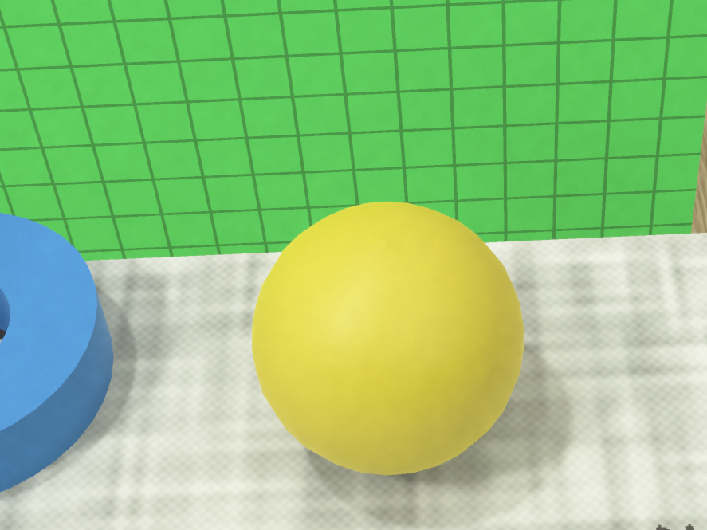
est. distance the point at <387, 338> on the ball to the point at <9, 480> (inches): 4
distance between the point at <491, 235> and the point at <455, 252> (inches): 23
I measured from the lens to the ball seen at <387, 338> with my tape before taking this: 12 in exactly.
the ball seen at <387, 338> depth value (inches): 12
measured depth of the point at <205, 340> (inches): 15
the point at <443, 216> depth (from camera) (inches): 13
